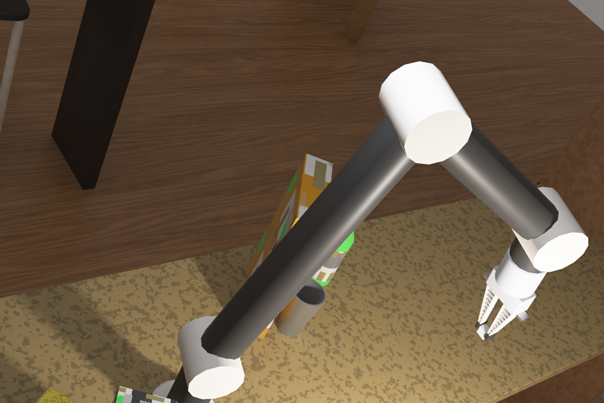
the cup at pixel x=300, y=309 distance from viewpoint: 163.1 centimetres
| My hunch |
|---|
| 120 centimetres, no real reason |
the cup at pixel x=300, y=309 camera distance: 163.1 centimetres
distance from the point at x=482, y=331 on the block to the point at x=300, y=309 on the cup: 34.4 centimetres
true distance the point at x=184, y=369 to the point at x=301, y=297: 41.6 centimetres
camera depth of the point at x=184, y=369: 133.1 centimetres
